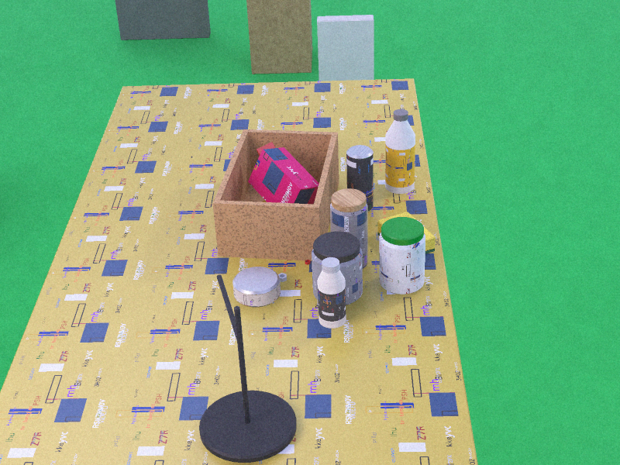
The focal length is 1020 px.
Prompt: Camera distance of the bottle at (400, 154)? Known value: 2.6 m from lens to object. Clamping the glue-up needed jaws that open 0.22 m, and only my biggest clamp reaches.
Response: 2.6 m.

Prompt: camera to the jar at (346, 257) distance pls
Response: 2.2 m.

